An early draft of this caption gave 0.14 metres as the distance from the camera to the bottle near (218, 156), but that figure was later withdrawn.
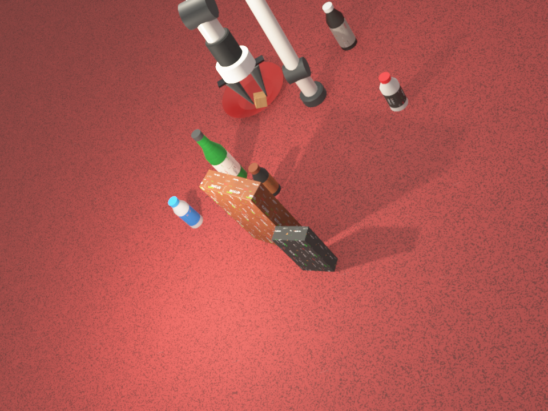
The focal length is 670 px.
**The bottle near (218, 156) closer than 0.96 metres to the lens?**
No.

